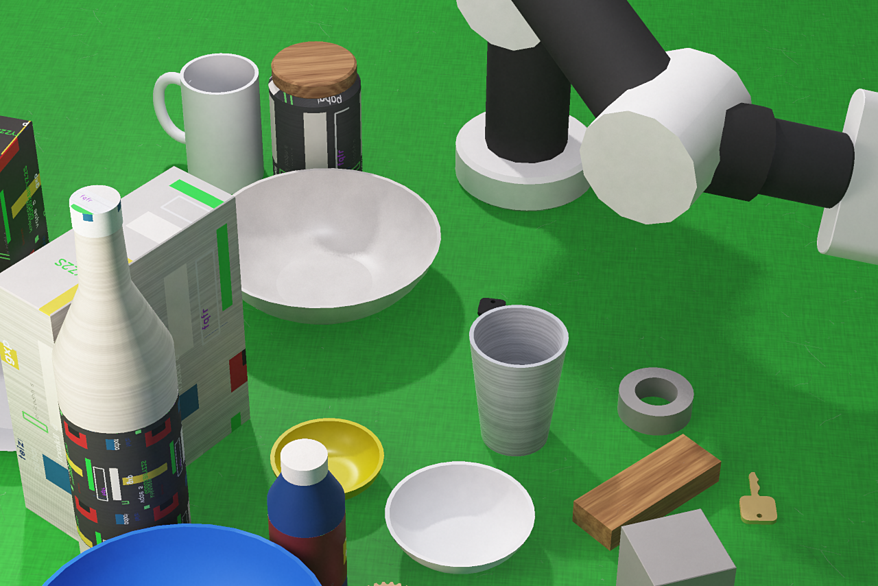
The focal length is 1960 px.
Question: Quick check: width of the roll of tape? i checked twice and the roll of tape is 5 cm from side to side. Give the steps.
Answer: Real size ≈ 5.0 cm (as stated)
No estimate is needed, so the answer is 5.0 cm.
